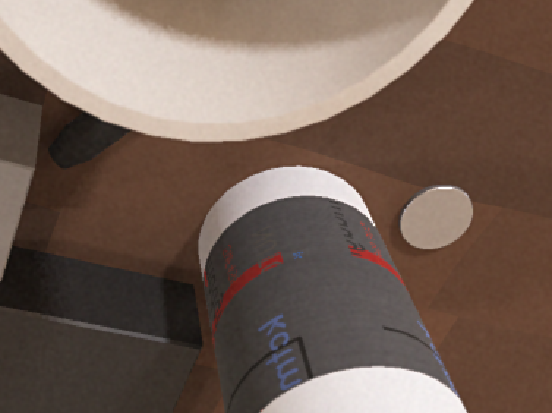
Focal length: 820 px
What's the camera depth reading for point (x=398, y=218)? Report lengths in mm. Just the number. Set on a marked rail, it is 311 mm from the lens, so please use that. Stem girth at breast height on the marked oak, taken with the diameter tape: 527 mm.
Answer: 311
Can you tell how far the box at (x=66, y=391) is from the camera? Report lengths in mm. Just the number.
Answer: 281
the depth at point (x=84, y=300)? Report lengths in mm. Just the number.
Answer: 276
